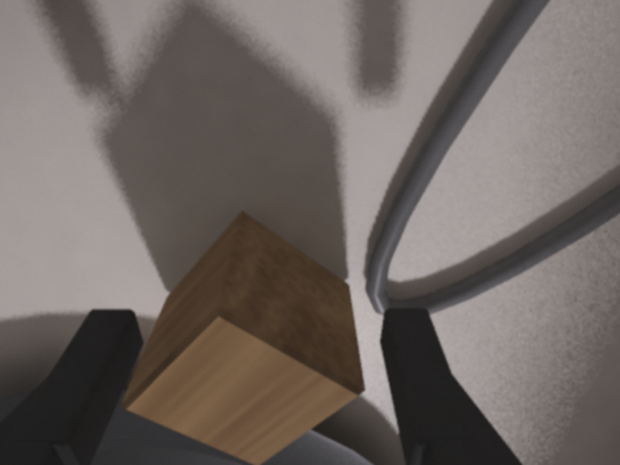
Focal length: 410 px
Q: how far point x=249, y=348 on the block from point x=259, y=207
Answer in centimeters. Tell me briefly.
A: Roughly 4.6 cm.
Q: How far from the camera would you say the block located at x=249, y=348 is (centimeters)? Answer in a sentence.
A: It's about 9.2 cm away.
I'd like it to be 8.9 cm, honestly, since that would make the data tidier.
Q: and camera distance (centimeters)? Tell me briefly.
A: Approximately 9.2 cm.
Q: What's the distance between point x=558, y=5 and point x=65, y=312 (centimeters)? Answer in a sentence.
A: It's about 17.3 cm.
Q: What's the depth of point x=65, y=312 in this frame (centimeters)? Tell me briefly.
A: Estimated at 14.4 cm.
